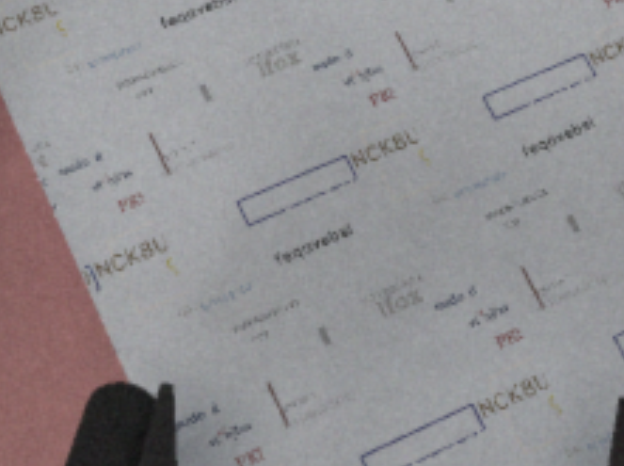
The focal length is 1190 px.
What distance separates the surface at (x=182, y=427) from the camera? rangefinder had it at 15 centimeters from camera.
15 centimeters
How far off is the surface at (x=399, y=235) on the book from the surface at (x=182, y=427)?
Approx. 3.9 centimeters
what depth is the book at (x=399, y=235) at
Approx. 16 centimeters
